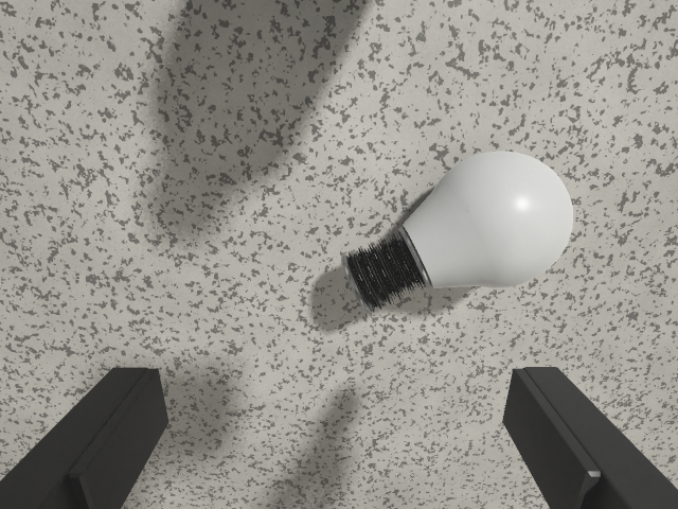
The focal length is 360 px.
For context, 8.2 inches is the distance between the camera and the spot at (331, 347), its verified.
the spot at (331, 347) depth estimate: 8.2 inches
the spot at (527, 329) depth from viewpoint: 8.2 inches
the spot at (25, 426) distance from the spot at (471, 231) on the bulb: 11 inches
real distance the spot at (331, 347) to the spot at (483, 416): 4.3 inches
